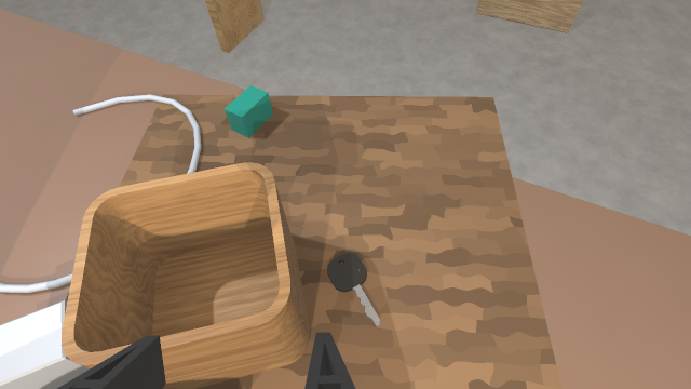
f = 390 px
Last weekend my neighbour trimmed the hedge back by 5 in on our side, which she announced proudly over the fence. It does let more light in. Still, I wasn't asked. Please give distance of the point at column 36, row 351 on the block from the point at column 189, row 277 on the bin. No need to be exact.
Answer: 4 in
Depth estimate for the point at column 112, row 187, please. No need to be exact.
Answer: 14 in
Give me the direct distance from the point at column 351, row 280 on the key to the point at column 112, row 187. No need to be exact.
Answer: 9 in
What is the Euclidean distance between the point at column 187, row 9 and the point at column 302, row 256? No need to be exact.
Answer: 75 in
